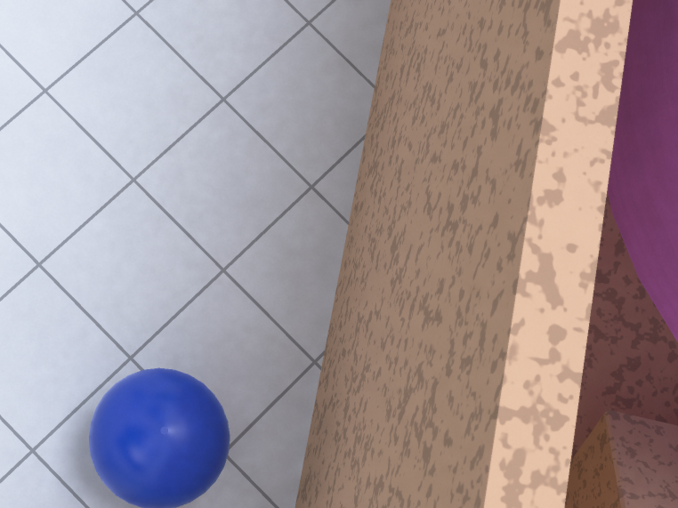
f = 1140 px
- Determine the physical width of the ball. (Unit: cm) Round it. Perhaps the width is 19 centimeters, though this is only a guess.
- 4 centimeters
